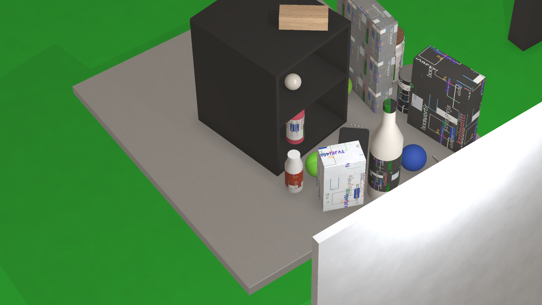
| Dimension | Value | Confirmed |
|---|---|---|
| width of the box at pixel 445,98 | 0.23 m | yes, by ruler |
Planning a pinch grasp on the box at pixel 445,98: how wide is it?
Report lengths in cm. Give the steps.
True size ≈ 23.0 cm (your figure)
No estimate is needed, so the answer is 23.0 cm.
